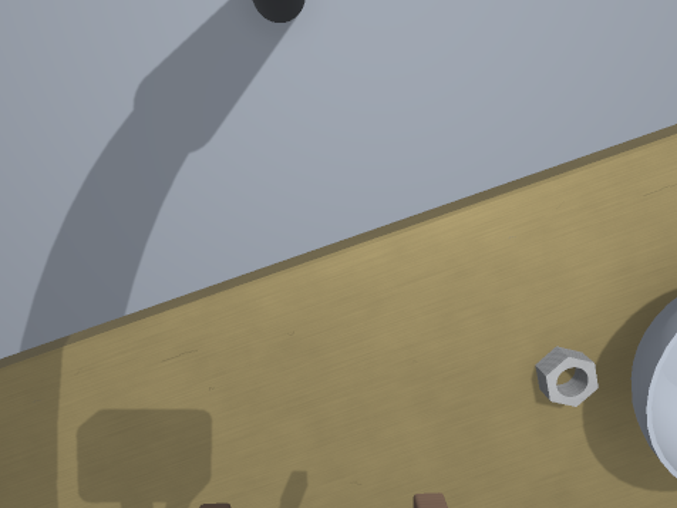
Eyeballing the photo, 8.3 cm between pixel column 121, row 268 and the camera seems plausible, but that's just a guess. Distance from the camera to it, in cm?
The camera is 101.3 cm from pixel column 121, row 268.
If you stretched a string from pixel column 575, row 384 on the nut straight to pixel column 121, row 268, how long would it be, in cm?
It comes to 86.8 cm.
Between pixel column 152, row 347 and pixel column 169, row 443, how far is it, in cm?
About 6.9 cm, straight-line.
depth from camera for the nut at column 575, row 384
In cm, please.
It's 35.5 cm away.
